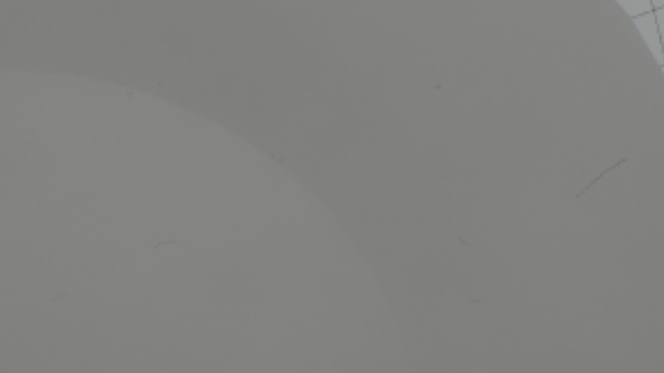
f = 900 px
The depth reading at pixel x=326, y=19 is 12.5 centimeters.
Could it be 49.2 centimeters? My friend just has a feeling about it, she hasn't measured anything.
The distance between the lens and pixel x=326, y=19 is 12.5 centimeters.
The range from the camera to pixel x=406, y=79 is 12.8 centimeters.
